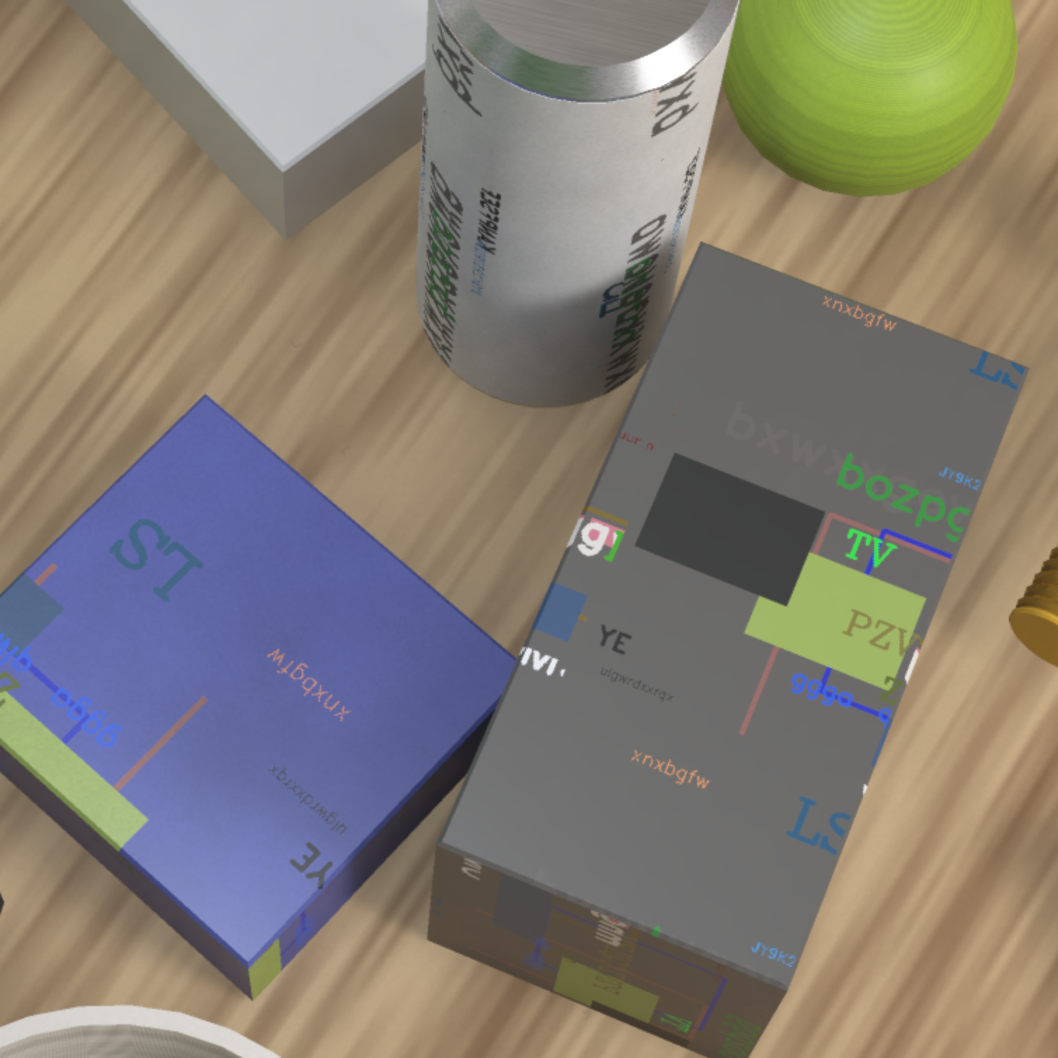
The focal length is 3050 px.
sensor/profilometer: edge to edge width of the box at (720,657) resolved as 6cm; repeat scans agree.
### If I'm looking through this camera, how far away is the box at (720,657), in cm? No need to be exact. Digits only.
50

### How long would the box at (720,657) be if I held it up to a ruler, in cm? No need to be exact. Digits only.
13

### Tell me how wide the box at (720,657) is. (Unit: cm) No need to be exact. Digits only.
6

